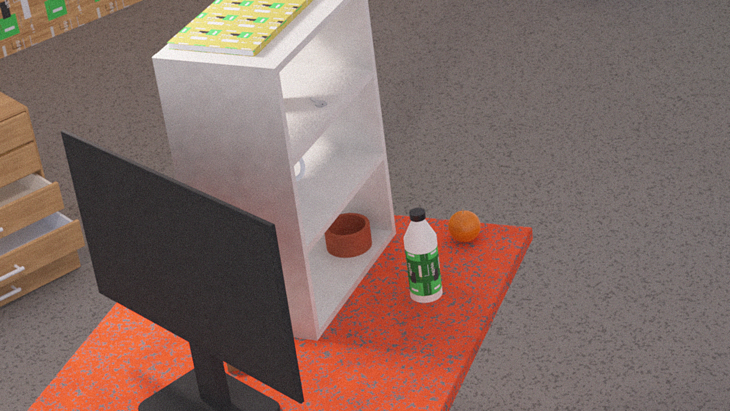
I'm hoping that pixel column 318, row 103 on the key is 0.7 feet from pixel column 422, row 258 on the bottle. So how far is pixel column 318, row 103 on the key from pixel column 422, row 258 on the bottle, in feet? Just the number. 1.1
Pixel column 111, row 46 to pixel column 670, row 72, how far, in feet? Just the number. 7
